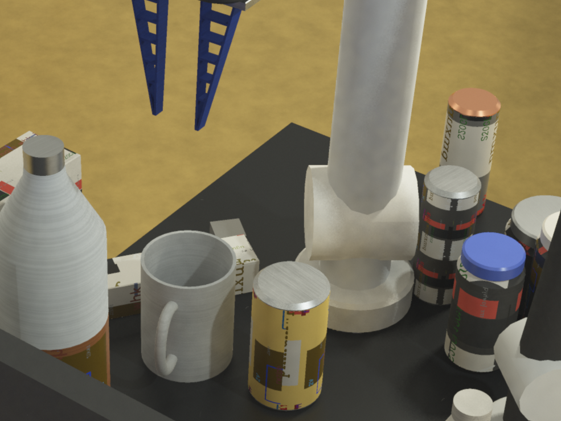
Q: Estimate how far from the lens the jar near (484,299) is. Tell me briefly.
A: It's about 50.4 inches away.
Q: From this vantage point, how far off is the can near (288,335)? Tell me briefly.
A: The depth is 48.2 inches.
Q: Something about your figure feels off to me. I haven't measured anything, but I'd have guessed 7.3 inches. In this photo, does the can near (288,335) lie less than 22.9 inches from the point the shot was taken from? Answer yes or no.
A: no
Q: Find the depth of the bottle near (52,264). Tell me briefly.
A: Looks like 41.5 inches.
